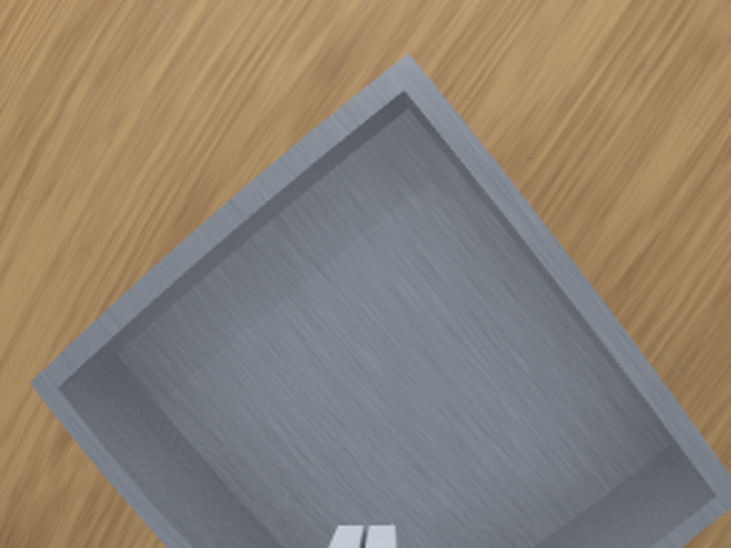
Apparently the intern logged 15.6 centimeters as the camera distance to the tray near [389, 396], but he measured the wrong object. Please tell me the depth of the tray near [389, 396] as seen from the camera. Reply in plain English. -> The distance between the lens and the tray near [389, 396] is 24.4 centimeters.
